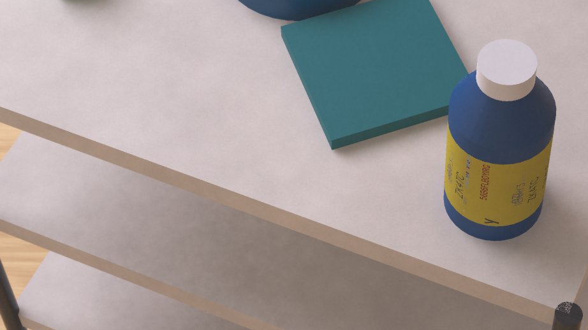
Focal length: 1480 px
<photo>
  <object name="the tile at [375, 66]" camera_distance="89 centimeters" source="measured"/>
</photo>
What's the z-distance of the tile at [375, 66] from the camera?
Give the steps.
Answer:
Depth ~ 89.0 cm (as stated)
So the depth is 89.0 cm.
